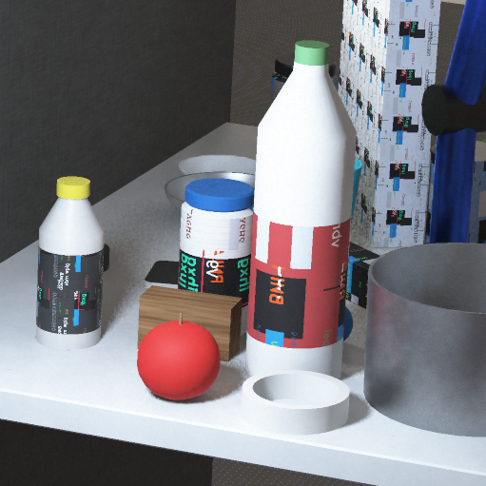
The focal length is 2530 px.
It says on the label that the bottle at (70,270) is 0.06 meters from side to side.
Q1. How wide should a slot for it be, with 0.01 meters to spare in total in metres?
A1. 0.07 meters

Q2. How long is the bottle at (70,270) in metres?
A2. 0.17 meters

